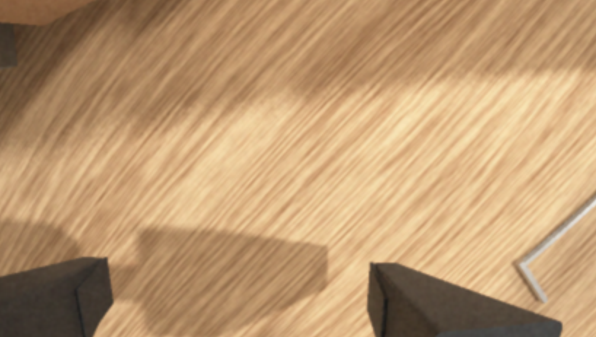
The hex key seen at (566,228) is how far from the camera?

0.174 metres.

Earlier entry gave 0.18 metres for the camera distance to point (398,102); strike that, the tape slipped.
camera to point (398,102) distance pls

0.165 metres.

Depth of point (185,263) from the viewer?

0.178 metres.

